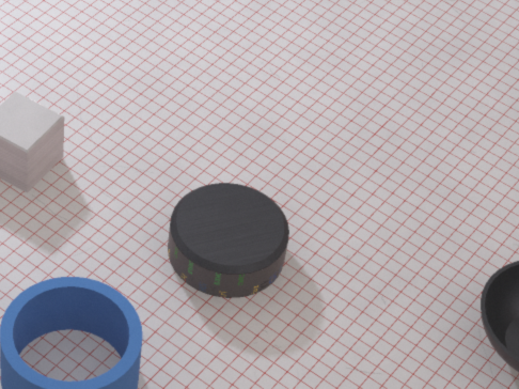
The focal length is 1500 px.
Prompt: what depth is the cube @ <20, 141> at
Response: About 1092 mm from the camera.

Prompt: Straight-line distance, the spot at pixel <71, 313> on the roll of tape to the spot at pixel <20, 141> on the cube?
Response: Estimated: 143 mm.

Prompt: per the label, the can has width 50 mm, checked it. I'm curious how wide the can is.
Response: 50 mm, going by the figure you gave.

